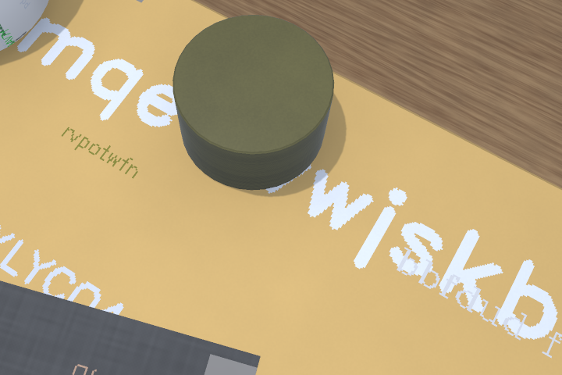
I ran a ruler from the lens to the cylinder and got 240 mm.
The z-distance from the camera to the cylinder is 240 mm.
